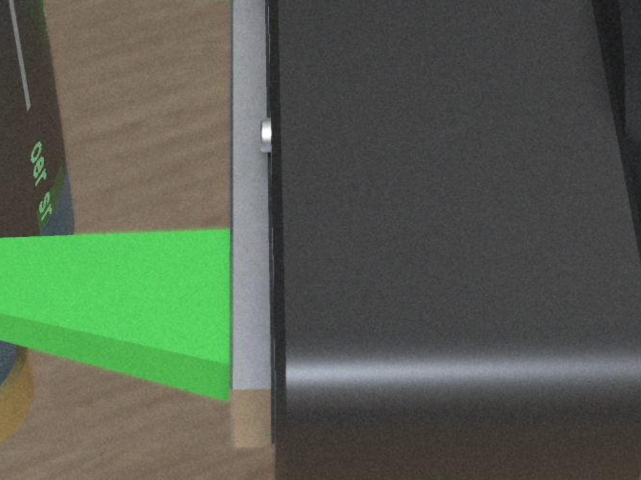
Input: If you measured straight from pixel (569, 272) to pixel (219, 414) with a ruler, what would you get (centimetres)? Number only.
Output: 130.2
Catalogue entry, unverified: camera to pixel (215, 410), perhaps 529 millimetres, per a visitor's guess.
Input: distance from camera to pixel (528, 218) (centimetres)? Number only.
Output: 23.3
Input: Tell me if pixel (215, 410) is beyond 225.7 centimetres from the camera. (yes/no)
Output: no
